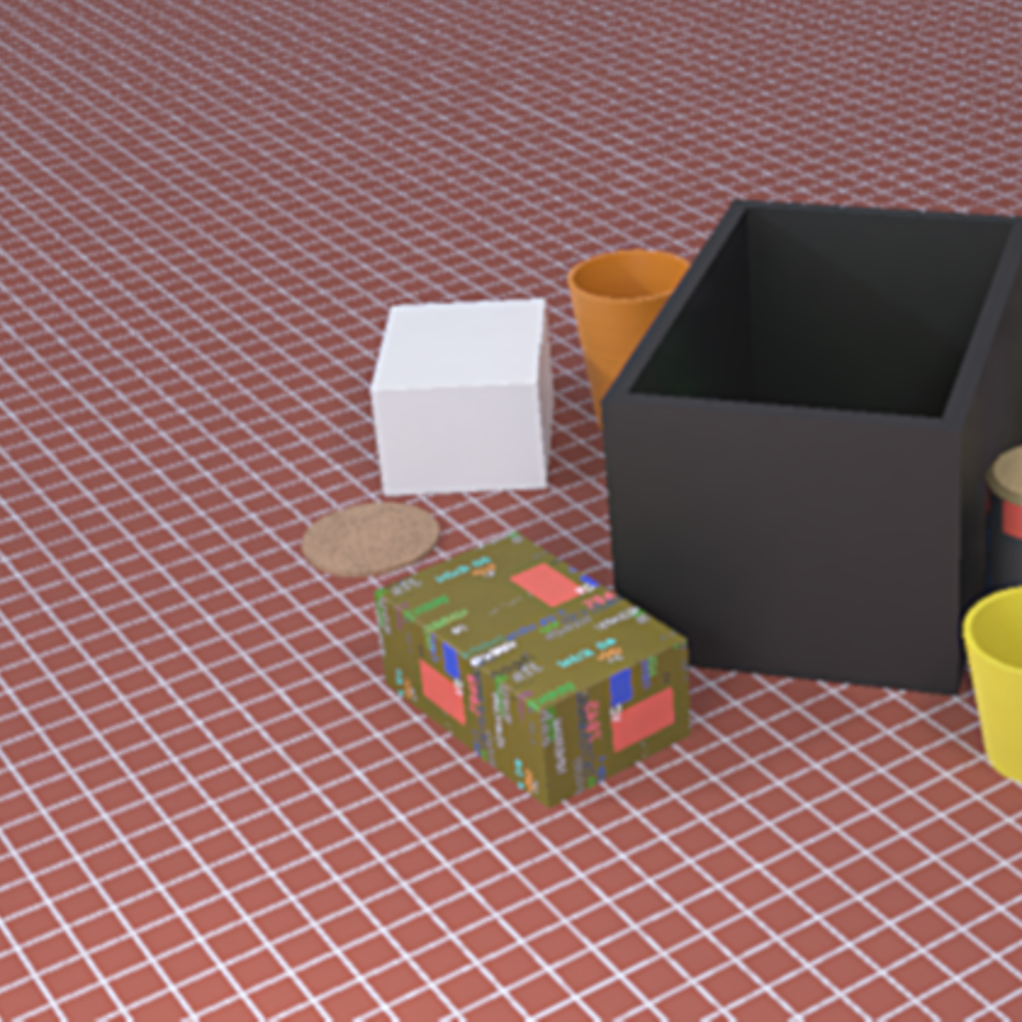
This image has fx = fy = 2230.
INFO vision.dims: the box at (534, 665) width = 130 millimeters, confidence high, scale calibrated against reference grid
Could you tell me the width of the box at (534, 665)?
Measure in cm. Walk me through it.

True span ≈ 13.0 cm (as stated)
There's nothing to calculate: the width is 13.0 cm.
